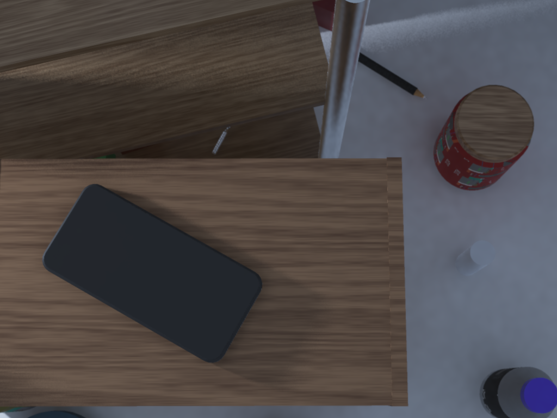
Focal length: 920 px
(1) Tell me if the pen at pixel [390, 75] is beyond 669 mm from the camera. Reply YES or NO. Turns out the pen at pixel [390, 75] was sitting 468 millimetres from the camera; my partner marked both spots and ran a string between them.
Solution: NO
